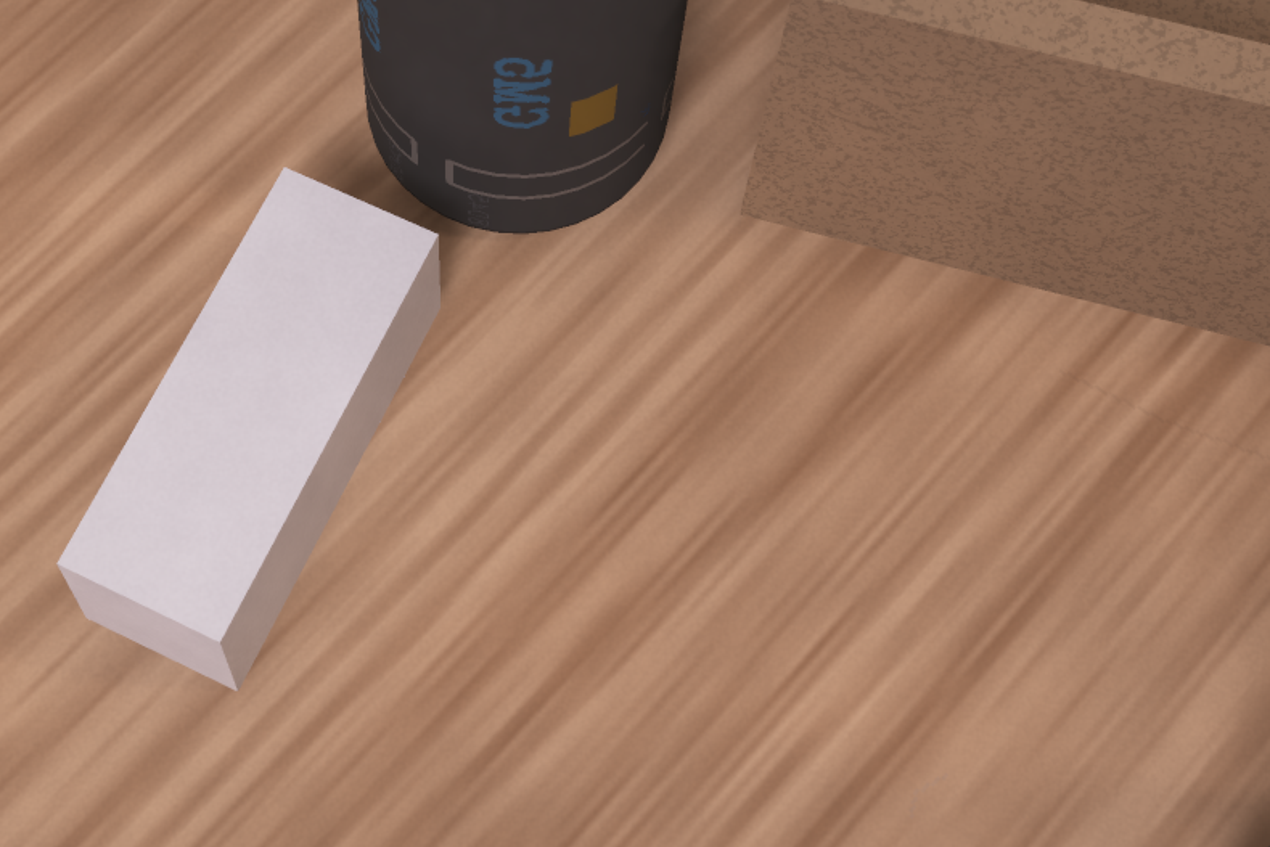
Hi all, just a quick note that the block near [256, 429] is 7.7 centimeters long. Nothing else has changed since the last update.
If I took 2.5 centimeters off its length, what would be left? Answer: 5.2 centimeters.
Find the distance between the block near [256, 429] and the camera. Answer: 36.2 centimeters.
